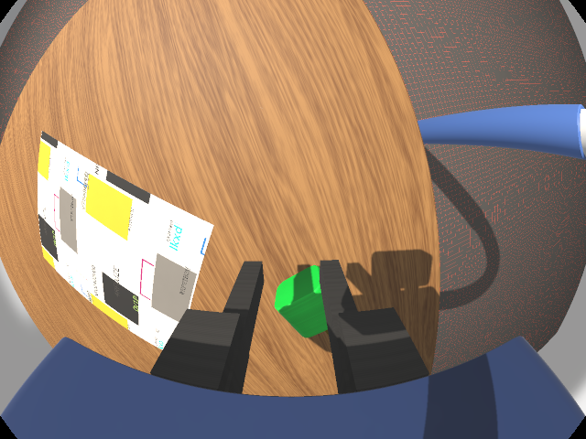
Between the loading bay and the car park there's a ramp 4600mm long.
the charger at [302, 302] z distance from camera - 140mm
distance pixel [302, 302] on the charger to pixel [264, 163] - 99mm
